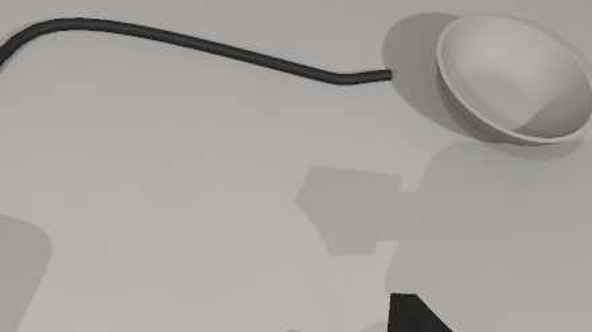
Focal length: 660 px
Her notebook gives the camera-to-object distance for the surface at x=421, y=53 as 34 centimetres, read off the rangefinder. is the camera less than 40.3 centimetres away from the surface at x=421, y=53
Yes.

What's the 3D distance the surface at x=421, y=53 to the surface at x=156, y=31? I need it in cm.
13.5 centimetres.

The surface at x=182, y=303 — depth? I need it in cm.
23.4 centimetres.

